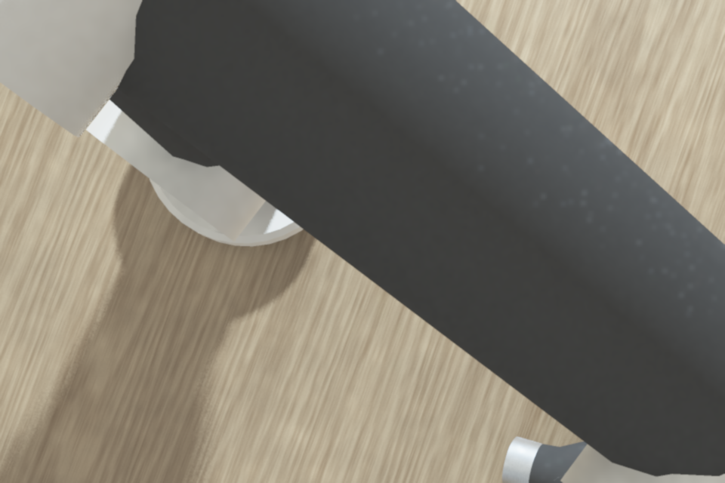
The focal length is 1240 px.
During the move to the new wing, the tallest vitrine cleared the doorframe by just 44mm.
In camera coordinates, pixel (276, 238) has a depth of 756mm.
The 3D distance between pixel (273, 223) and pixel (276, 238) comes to 15mm.
